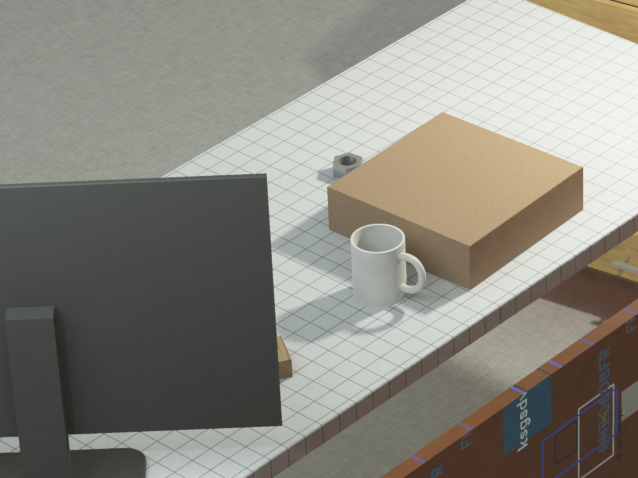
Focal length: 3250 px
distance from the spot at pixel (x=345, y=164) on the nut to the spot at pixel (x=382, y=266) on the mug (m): 0.35
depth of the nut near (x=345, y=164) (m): 4.46
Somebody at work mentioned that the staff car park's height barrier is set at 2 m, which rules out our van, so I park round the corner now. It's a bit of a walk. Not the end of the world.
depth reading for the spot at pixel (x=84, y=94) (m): 6.18
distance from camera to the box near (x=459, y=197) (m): 4.26
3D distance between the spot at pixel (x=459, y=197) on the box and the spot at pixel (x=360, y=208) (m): 0.13
